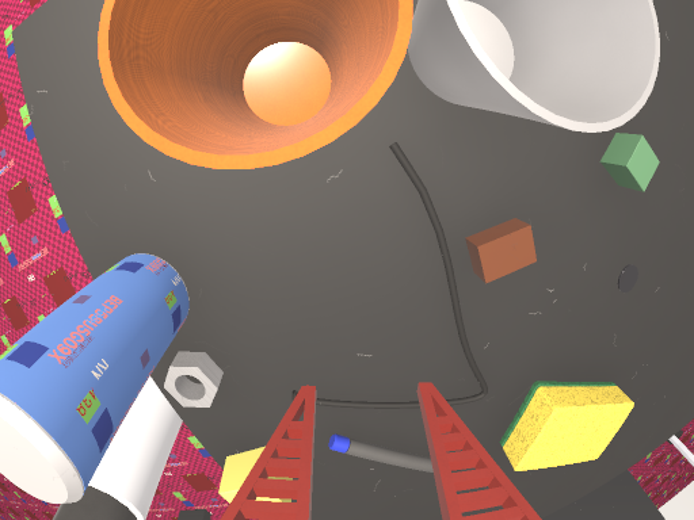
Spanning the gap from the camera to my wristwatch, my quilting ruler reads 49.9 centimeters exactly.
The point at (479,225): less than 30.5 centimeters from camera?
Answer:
yes
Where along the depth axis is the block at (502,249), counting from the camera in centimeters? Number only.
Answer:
18.1
